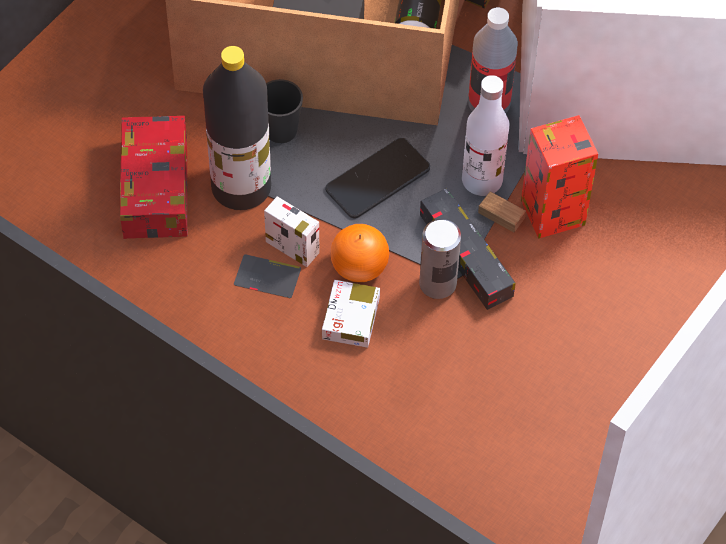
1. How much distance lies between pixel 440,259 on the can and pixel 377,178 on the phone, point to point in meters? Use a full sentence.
Pixel 440,259 on the can and pixel 377,178 on the phone are 0.24 meters apart.
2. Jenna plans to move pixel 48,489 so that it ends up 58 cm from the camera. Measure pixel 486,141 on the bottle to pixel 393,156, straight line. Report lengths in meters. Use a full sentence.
Taking depth into account, pixel 486,141 on the bottle and pixel 393,156 are 0.19 meters apart.
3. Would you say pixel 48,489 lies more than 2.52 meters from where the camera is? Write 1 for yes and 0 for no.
1
